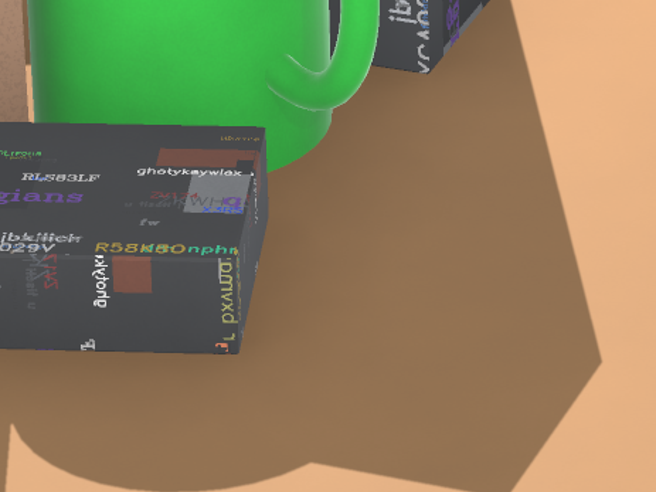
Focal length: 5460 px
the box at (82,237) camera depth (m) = 1.3
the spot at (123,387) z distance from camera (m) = 1.3
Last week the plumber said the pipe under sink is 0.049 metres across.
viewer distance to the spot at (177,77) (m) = 1.4
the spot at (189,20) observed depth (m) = 1.4
